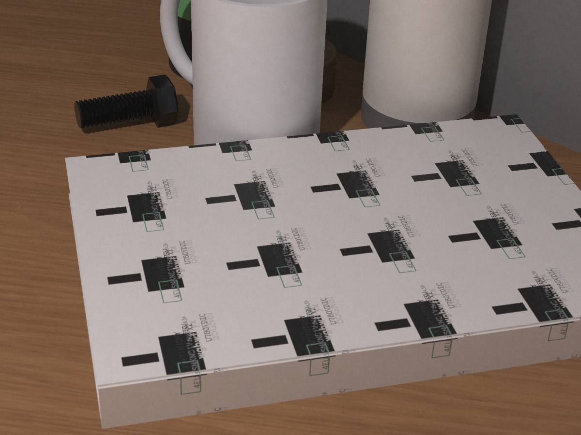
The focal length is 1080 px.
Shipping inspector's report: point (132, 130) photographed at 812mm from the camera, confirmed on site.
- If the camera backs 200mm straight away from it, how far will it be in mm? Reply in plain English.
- That comes to 1012mm.
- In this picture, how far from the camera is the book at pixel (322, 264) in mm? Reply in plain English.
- The scene depth at the book at pixel (322, 264) is 635mm.
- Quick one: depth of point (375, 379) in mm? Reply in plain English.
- Relative to the camera, point (375, 379) sits at a depth of 591mm.
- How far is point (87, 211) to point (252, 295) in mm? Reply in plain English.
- The distance from point (87, 211) to point (252, 295) is 130mm.
